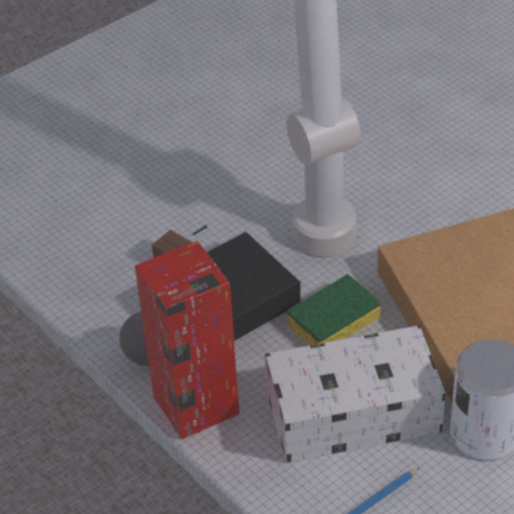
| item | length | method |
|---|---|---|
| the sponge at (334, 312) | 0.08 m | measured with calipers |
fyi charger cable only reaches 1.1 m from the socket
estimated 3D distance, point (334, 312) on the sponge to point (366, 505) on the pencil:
0.21 m
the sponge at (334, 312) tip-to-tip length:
0.08 m
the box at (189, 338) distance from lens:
1.27 m
